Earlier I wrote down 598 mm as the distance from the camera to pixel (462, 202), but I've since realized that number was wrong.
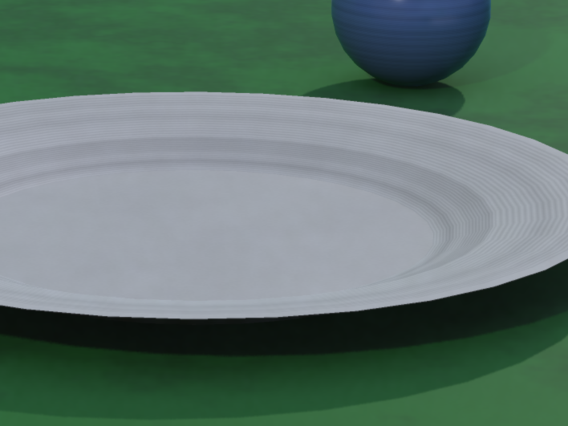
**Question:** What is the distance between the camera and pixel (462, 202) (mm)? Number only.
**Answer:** 712

